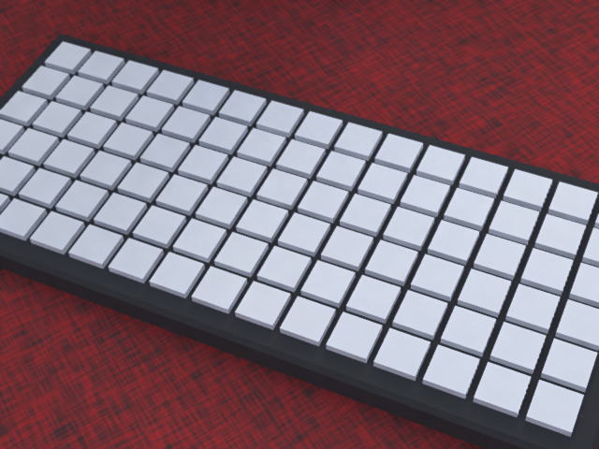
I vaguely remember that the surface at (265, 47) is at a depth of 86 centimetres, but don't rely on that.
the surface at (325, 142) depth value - 44 centimetres
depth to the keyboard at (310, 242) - 40 centimetres
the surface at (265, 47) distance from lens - 51 centimetres
